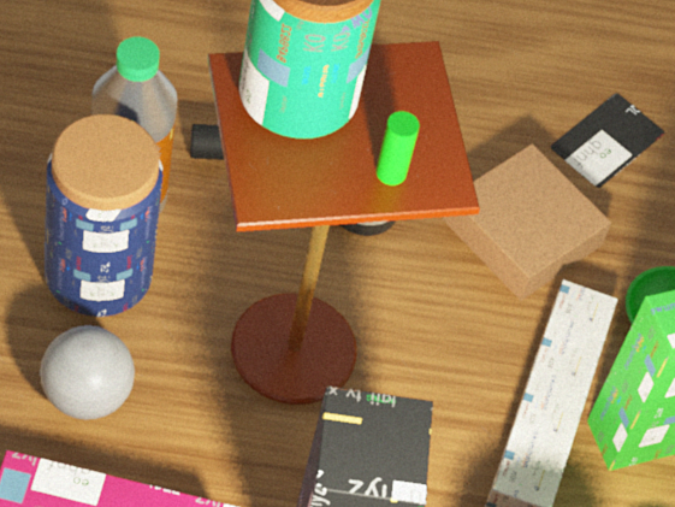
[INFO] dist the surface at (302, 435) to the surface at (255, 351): 0.07 metres
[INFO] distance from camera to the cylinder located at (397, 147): 1.3 metres
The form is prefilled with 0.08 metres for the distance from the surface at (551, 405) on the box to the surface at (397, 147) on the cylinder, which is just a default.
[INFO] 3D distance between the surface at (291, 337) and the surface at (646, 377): 0.27 metres
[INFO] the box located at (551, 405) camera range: 1.54 metres
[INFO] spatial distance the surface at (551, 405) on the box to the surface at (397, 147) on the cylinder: 0.32 metres
